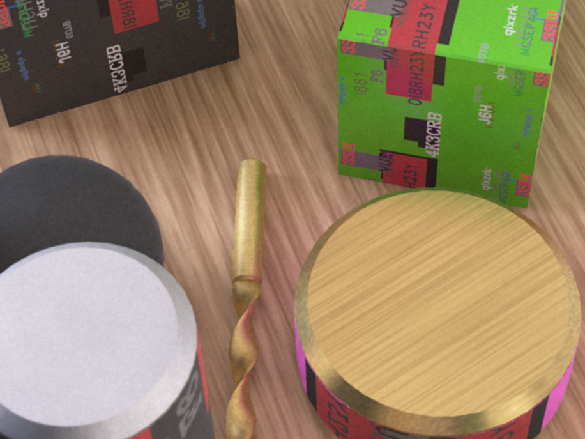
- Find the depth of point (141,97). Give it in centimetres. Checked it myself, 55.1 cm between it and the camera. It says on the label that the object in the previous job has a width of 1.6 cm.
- The depth is 55.1 cm.
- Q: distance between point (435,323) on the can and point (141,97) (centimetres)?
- I get 15.2 cm.
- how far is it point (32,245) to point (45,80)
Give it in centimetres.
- It comes to 10.2 cm.
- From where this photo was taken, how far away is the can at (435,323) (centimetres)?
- Depth: 45.8 cm.
